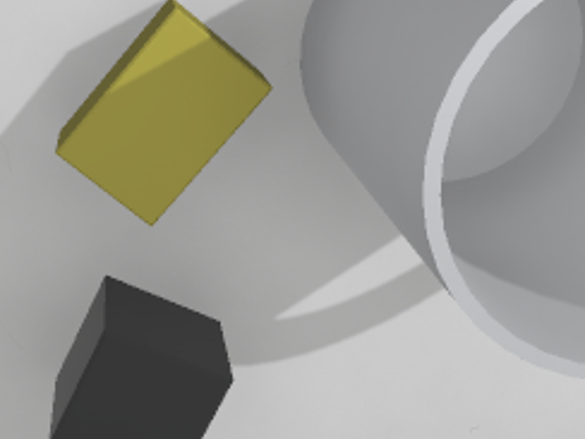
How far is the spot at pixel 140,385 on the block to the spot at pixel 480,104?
Somewhere around 12 cm.
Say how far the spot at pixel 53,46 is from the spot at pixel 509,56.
I'd say 13 cm.
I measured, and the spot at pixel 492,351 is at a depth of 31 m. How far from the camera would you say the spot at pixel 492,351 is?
I think there's been a mix-up: it looks like 31 cm, not 31 m.
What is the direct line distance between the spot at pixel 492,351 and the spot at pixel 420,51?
Roughly 16 cm.
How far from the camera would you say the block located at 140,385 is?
Looks like 25 cm.
